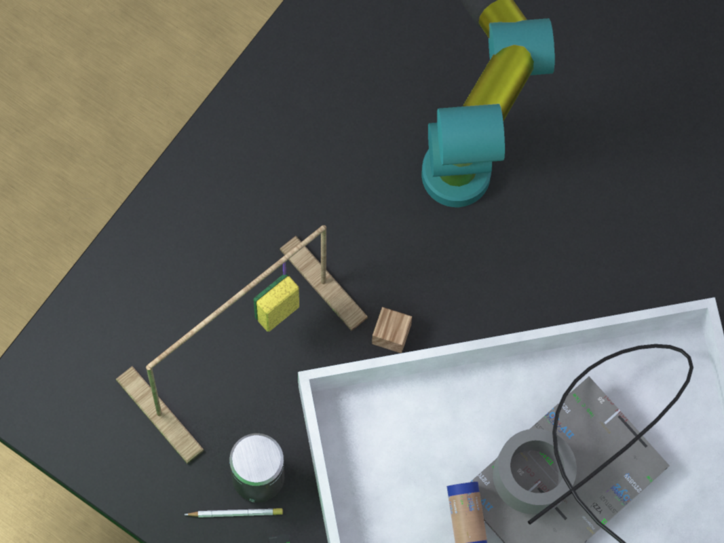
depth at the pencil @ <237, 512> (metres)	3.76
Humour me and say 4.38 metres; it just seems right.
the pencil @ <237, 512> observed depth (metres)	3.76
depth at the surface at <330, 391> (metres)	3.82
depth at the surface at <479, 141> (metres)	3.58
